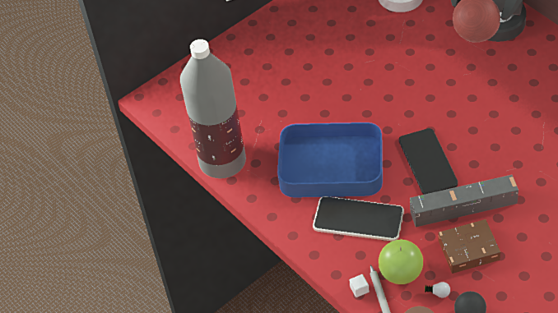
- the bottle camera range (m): 2.13
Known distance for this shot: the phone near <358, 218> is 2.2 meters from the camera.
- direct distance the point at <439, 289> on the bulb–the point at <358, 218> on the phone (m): 0.21
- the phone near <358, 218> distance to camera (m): 2.2
